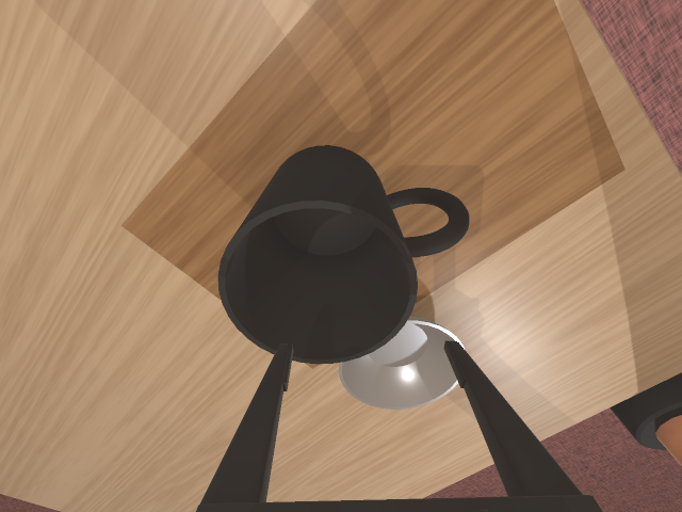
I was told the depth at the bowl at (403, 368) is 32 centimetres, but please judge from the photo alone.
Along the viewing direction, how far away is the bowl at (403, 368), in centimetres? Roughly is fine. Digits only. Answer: 31
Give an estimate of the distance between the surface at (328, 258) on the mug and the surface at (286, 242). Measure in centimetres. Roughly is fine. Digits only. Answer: 4
